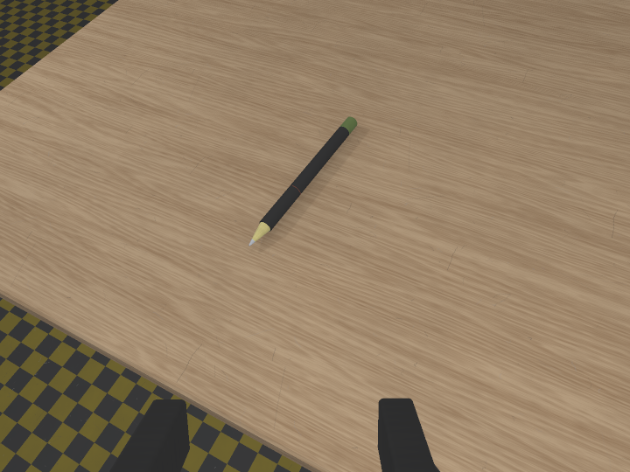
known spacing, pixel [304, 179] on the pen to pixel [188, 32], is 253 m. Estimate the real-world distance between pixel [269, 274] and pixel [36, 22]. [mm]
roughly 1838 mm
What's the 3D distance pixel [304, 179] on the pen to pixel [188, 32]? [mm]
That 253 m doesn't fit this picture. I'd estimate 253 mm.
